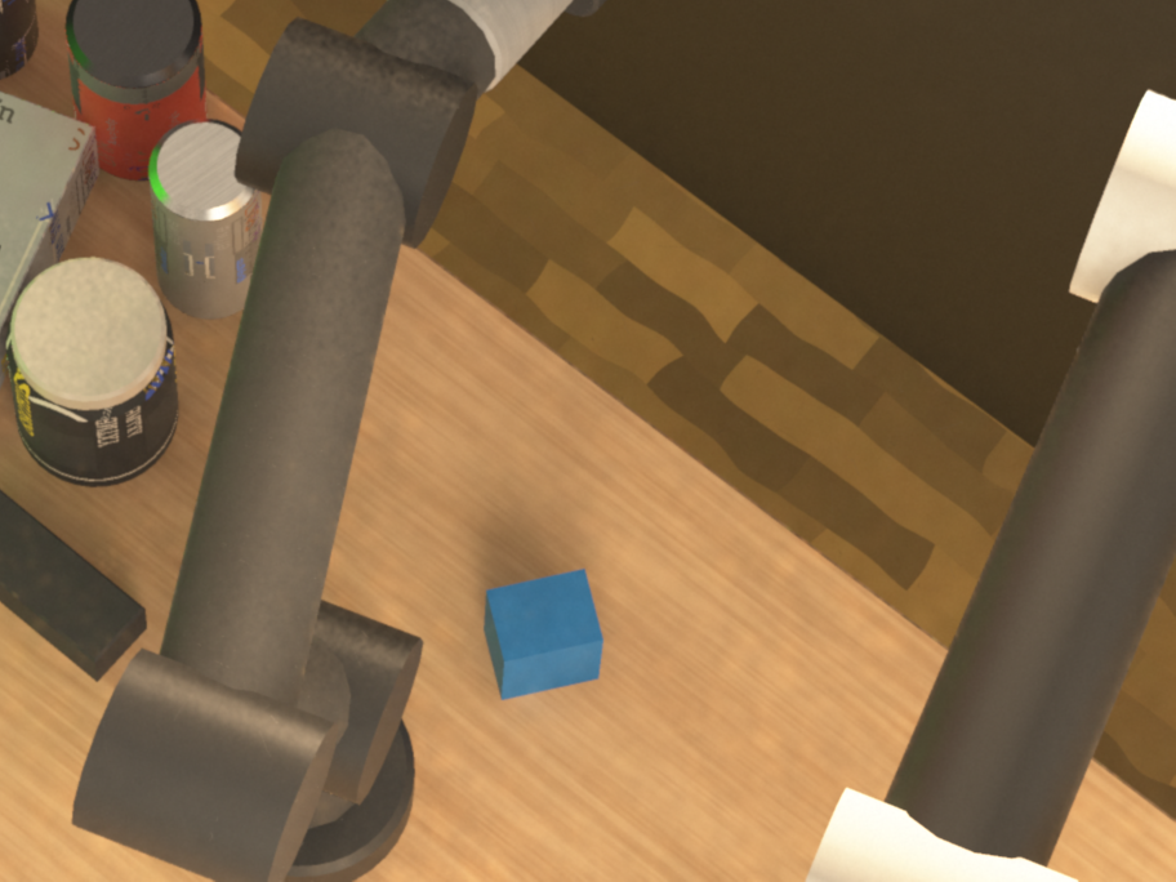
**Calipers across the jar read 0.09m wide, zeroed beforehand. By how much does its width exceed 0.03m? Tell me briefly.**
That would be 0.06m.

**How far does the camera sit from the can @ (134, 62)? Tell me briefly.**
3.31m.

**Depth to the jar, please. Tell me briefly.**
It's 3.25m away.

